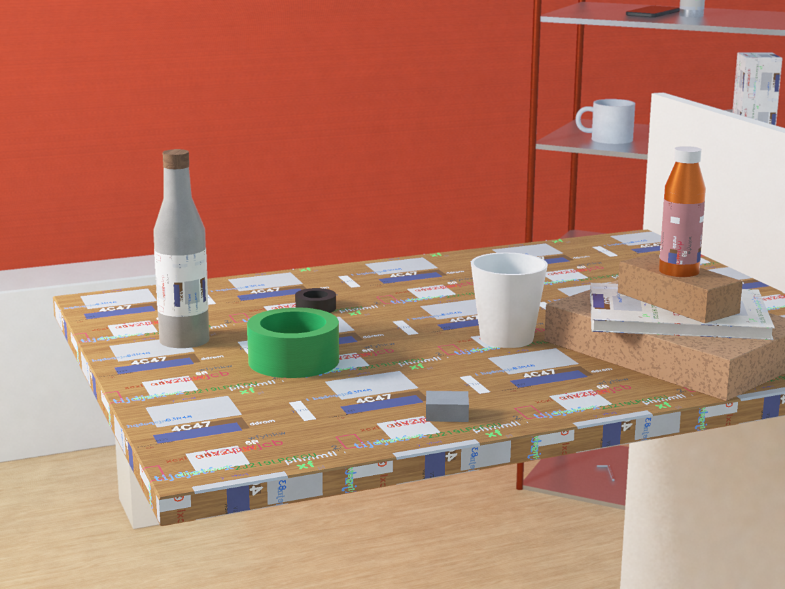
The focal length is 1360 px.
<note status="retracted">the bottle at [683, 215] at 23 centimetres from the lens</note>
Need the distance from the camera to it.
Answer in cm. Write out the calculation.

Physical size: about 4.5 cm
Edge pixels: (662, 210), (703, 212)
Size in the image = sqrt((703 - 662)^2 + (212 - 210)^2) = 41 px
Depth = focal length * physical size / size in the image = 1360 * 4.5 / 41 = 149.3 cm
